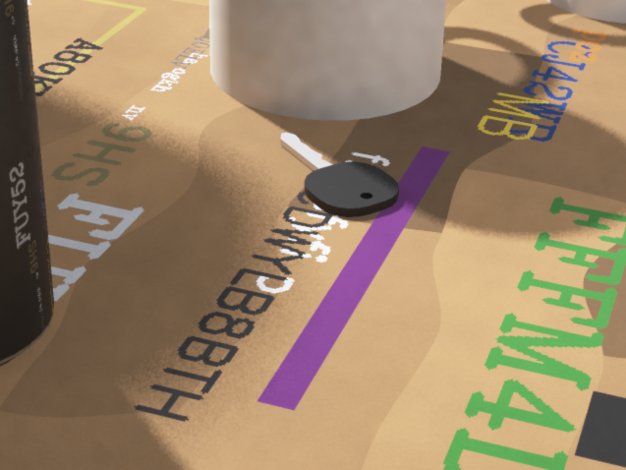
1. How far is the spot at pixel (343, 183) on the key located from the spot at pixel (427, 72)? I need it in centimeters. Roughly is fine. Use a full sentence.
In the real scene, the spot at pixel (343, 183) on the key and the spot at pixel (427, 72) are separated by 8 centimetres, point to point.
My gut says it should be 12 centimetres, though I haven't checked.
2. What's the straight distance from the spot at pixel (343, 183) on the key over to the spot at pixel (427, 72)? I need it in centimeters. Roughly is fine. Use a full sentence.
As the crow flies, the spot at pixel (343, 183) on the key to the spot at pixel (427, 72) is 8 centimetres.
